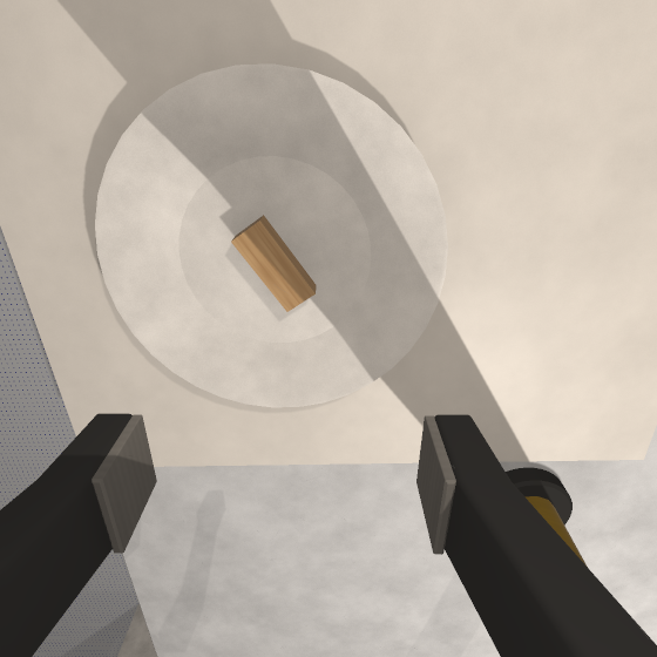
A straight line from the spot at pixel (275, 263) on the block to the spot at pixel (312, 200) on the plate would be 2.1 inches long.
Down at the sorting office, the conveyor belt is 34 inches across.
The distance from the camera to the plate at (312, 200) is 12.9 inches.
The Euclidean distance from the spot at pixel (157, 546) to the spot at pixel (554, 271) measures 19.7 inches.
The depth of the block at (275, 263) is 13 inches.
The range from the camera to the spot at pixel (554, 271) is 13.9 inches.
